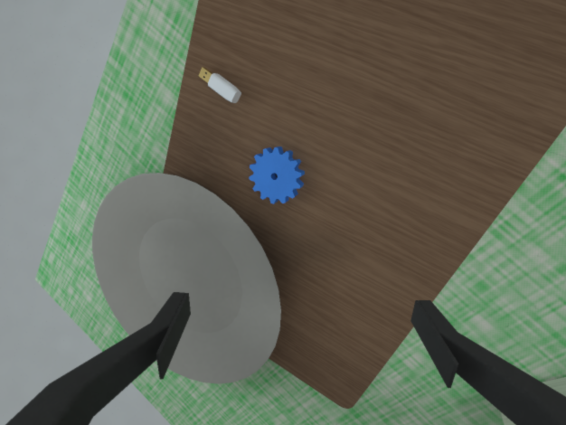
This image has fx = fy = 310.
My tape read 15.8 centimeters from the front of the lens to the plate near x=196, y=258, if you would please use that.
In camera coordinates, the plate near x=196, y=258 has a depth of 15.8 centimeters.
